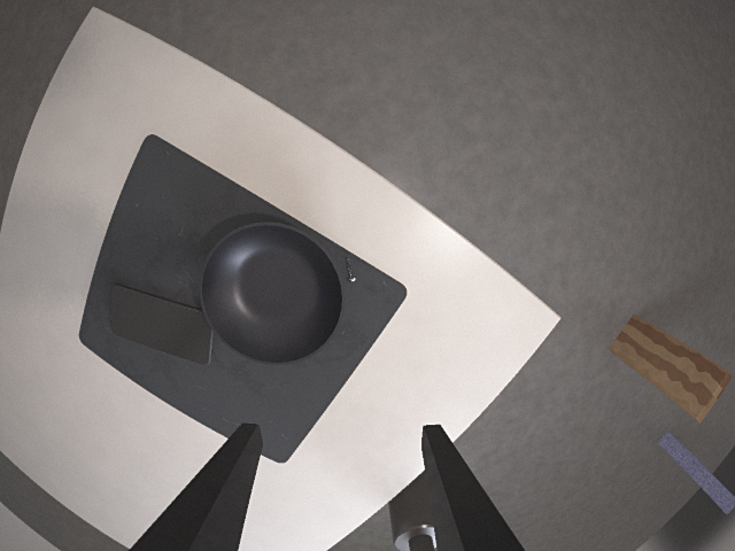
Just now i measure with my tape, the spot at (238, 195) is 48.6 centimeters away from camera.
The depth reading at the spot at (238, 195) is 48.6 centimeters.
